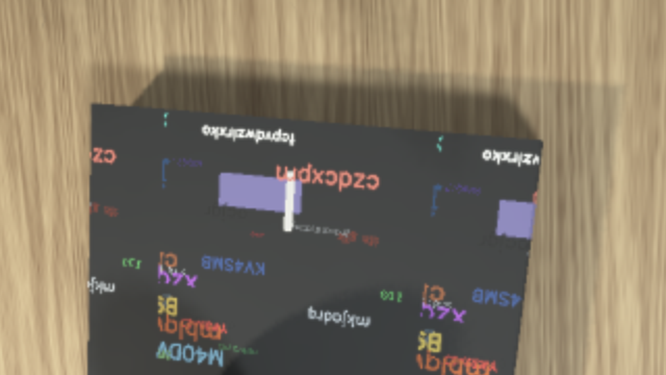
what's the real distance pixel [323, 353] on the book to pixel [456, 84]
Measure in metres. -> approximately 0.111 m
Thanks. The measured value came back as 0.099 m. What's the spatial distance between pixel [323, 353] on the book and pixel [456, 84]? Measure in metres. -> 0.099 m
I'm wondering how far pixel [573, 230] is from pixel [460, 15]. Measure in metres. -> approximately 0.078 m
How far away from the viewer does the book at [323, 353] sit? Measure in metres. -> approximately 0.209 m
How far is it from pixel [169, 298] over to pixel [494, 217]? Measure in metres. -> approximately 0.114 m
